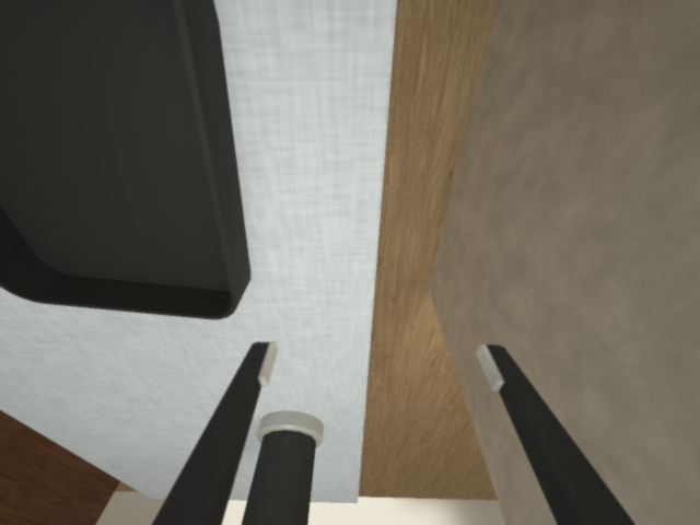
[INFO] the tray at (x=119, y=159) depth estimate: 15.4 centimetres
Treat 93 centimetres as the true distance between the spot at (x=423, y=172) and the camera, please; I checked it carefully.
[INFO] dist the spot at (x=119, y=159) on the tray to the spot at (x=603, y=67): 59.5 centimetres
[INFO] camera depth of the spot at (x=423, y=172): 93 centimetres
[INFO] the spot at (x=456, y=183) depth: 92.1 centimetres
